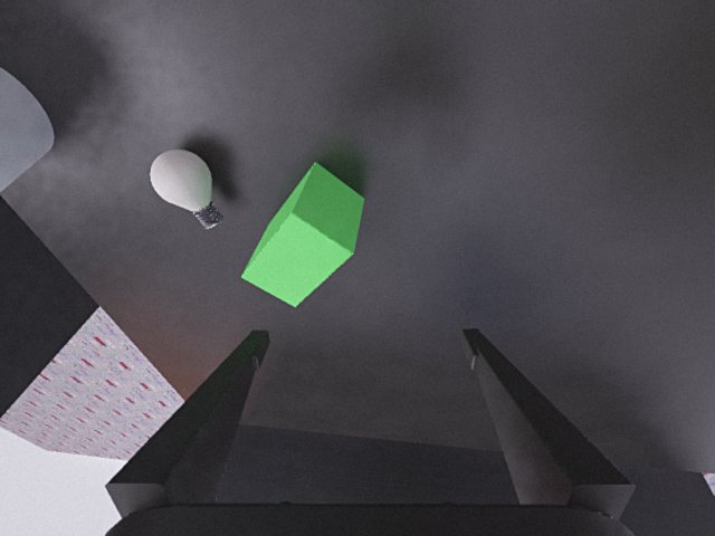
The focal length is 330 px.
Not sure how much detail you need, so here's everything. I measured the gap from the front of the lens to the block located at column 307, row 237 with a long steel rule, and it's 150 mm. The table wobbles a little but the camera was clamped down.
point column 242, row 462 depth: 504 mm.
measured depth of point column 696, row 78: 133 mm.
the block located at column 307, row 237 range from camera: 150 mm.
